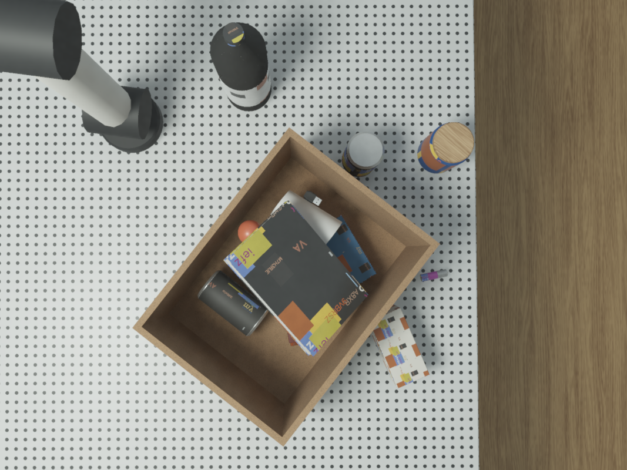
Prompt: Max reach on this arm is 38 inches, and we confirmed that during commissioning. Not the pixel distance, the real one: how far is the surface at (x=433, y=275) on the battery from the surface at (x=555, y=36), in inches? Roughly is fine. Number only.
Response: 42

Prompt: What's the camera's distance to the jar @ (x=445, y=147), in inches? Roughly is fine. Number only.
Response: 43

